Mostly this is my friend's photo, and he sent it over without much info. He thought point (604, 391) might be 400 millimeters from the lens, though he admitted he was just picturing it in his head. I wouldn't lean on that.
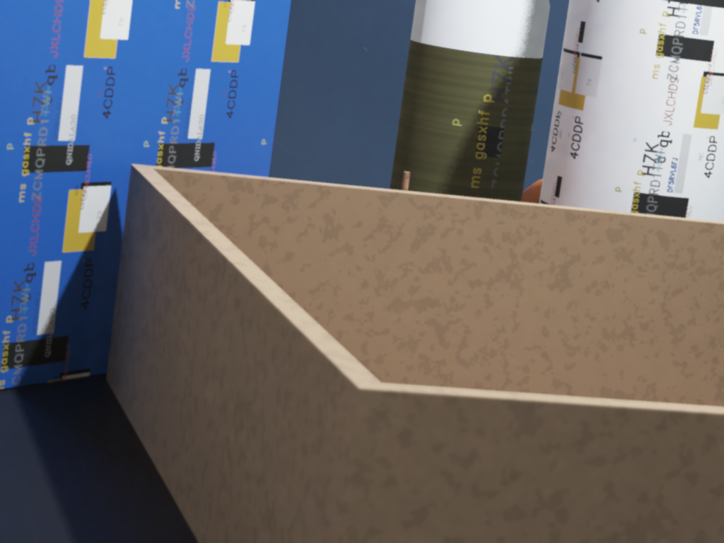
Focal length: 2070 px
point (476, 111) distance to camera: 909 millimeters
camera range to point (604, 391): 753 millimeters
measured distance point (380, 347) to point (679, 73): 178 millimeters
